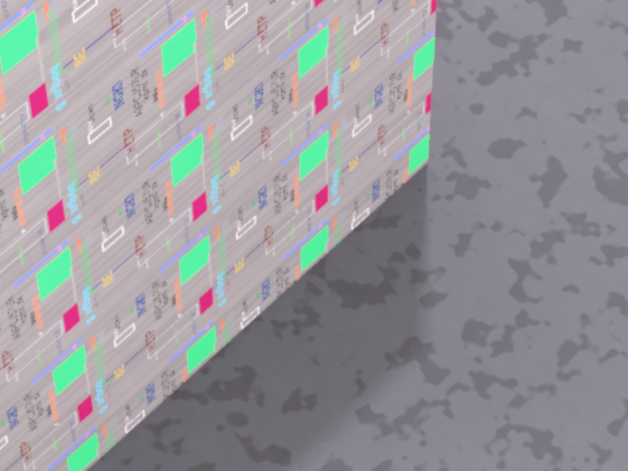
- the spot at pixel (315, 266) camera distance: 863 millimetres
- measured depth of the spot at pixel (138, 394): 816 millimetres
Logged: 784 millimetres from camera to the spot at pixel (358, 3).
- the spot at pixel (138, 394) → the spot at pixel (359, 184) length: 103 millimetres
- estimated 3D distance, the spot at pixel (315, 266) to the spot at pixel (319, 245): 10 millimetres
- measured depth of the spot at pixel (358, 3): 784 millimetres
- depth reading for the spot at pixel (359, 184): 866 millimetres
